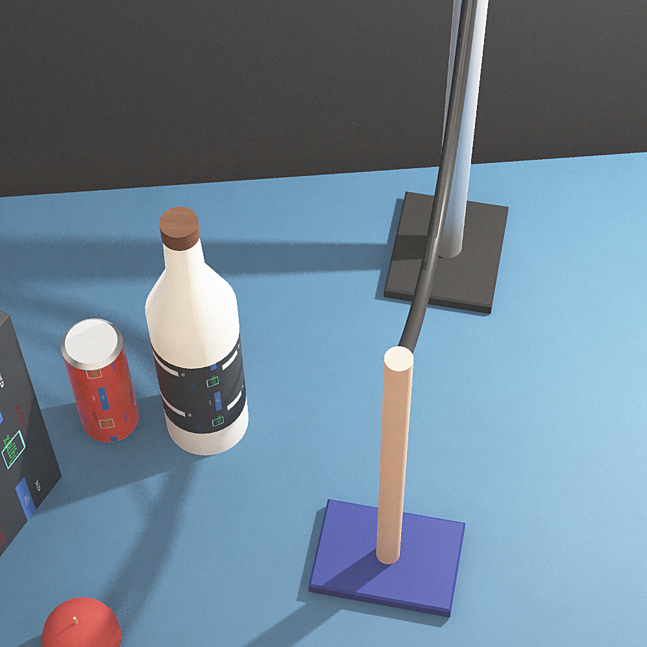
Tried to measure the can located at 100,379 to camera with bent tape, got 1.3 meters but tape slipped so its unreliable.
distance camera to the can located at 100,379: 1.32 meters
